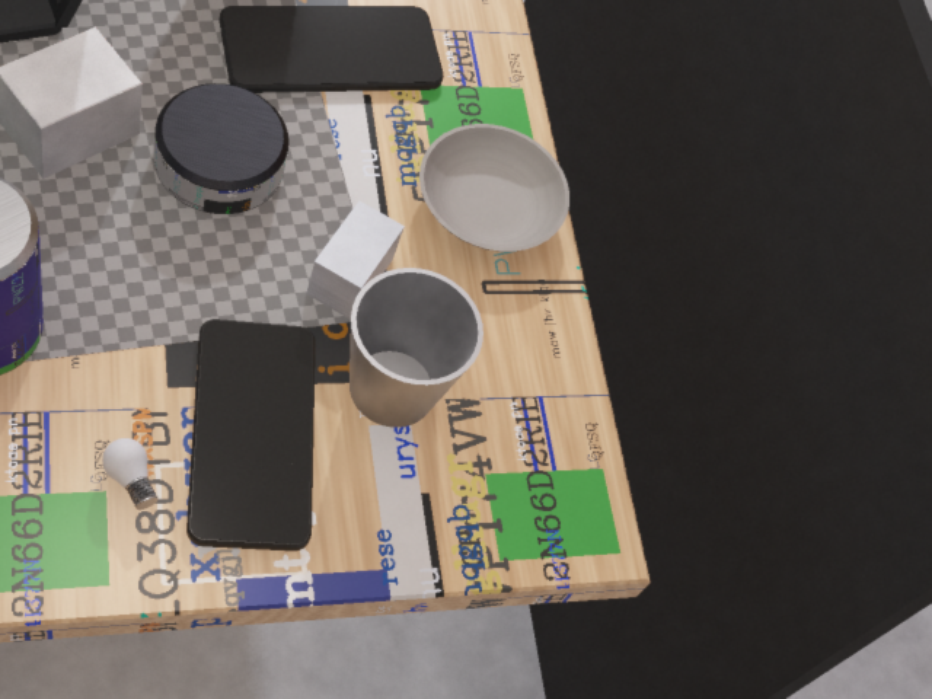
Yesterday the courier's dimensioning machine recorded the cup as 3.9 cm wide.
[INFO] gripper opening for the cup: 3.9 cm
